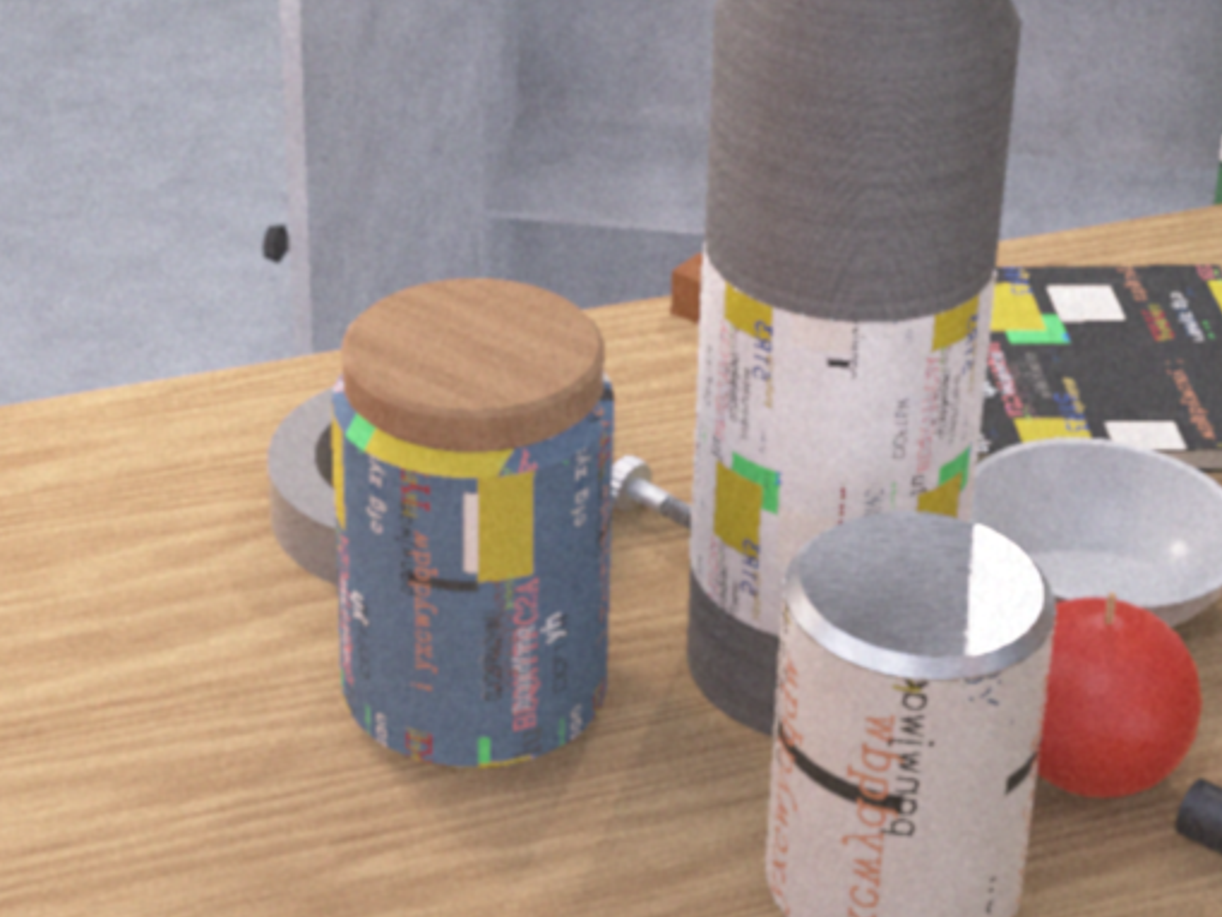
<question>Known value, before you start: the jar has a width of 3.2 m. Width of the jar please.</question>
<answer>That 3.2 m doesn't fit this picture. I'd estimate 3.2 inches.</answer>
